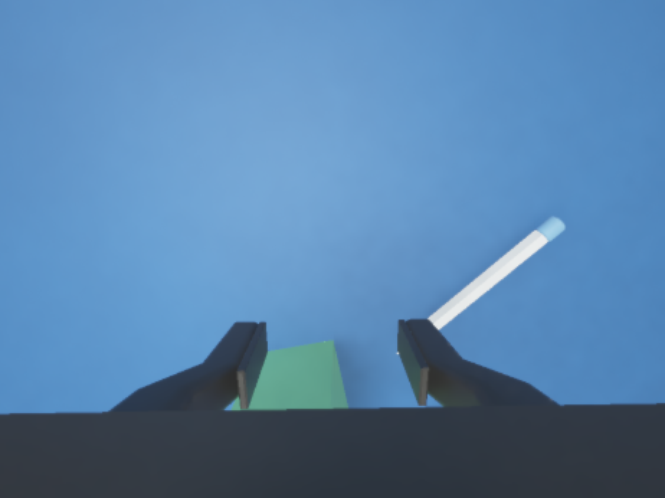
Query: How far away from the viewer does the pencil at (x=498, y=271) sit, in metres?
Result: 0.205 metres
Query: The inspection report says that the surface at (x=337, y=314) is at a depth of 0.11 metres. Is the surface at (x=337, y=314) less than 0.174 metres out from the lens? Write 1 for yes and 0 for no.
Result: 1
